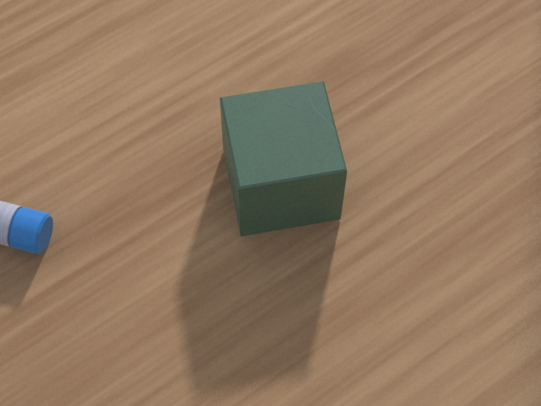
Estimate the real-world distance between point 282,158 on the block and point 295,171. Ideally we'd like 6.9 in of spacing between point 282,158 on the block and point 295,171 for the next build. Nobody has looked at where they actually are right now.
approx. 0.3 in

